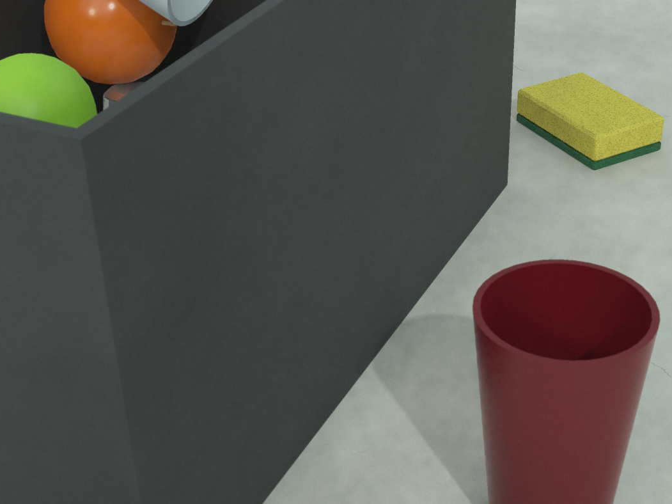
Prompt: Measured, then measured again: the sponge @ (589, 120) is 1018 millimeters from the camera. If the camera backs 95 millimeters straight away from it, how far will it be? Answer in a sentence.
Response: Going by the figure you gave, it's 1113 millimeters.

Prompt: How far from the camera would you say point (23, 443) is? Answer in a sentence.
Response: The distance from the camera to point (23, 443) is 584 millimeters.

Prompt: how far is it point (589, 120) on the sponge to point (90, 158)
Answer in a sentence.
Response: The segment joining point (589, 120) on the sponge and point (90, 158) has a length of 635 millimeters.

